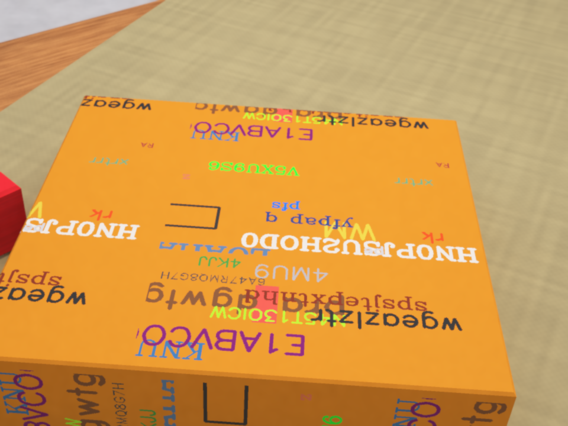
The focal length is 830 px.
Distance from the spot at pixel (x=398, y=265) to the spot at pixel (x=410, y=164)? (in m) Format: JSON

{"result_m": 0.056}

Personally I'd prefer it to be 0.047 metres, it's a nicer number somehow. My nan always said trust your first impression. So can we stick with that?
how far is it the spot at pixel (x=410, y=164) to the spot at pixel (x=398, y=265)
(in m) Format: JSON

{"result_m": 0.056}

